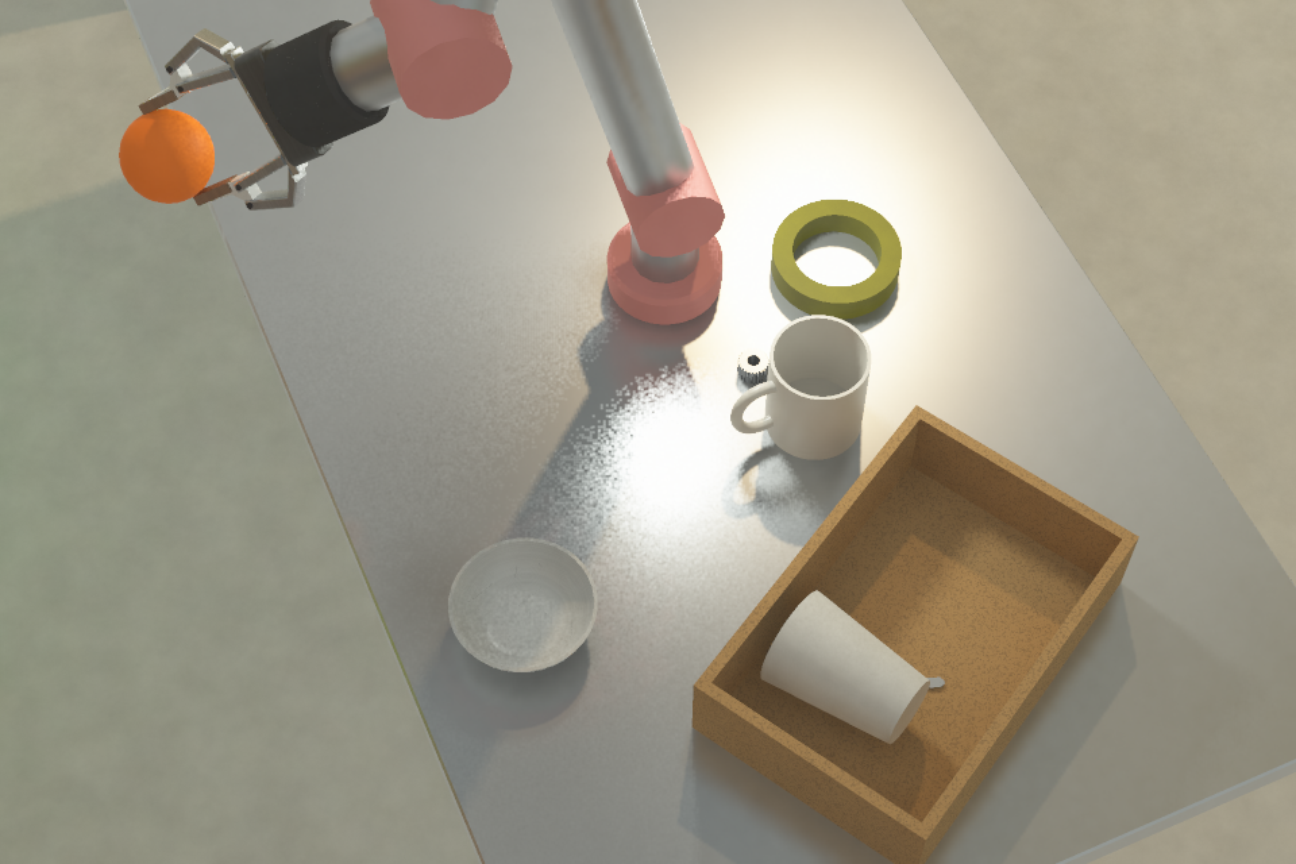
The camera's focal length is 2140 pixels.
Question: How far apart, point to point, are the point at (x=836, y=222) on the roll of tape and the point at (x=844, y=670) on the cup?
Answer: about 0.46 meters

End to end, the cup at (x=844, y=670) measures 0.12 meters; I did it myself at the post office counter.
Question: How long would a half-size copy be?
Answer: 0.06 meters

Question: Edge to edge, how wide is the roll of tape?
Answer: about 0.11 meters

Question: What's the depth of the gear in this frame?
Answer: about 1.84 meters

